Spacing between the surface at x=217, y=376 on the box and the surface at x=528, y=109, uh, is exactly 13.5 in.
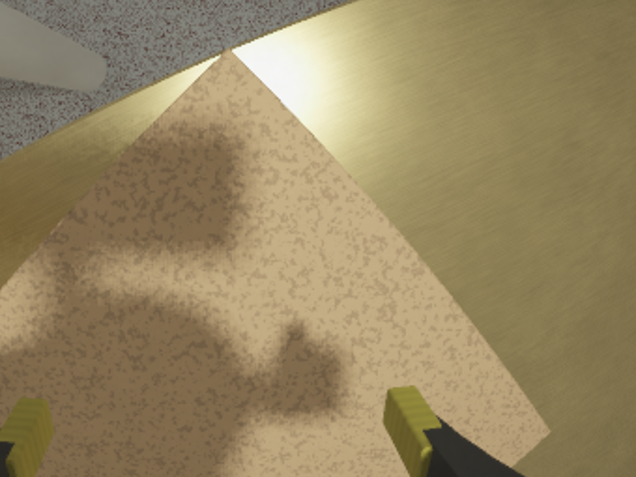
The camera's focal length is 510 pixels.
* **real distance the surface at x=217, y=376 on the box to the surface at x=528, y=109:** 13.5 in.
